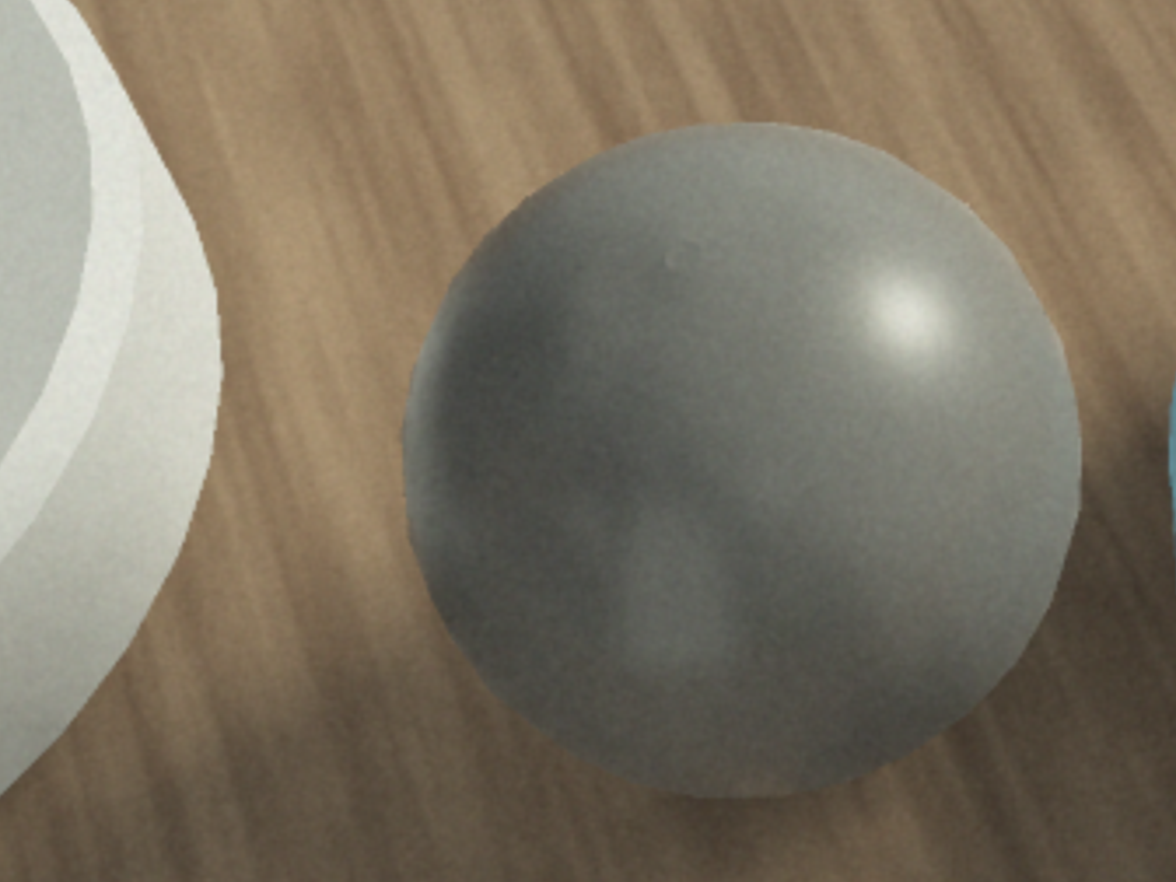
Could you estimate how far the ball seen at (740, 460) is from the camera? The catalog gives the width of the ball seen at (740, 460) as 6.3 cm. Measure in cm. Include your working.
Real size = 6.3 cm (your figure)
Endpoints: (404, 460), (1079, 460)
Size in pixels = 1079 − 404 = 675 px
Focal length ≈ 2820 px
Distance = focal length × real size ÷ size in pixels = 2820 × 6.3 ÷ 675 = 26.3 cm
